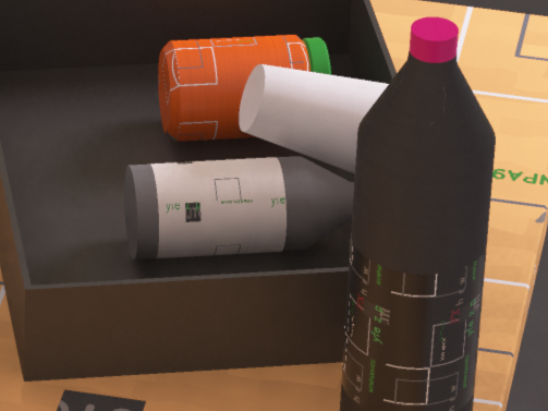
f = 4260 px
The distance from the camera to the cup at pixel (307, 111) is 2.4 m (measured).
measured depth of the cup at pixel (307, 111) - 2.4 m.
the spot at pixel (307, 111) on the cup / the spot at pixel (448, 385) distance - 0.2 m.
